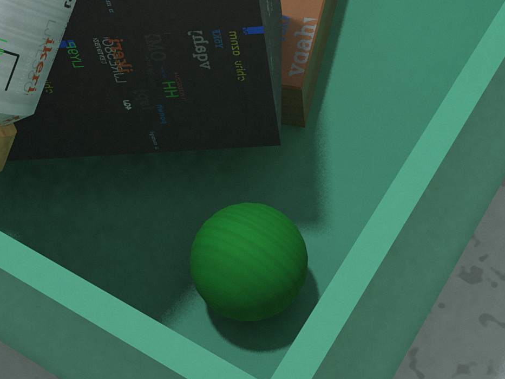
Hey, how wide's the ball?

3.9 centimetres

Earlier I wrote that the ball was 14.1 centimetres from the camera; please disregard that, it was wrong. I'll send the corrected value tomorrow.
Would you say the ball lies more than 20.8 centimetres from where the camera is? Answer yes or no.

yes

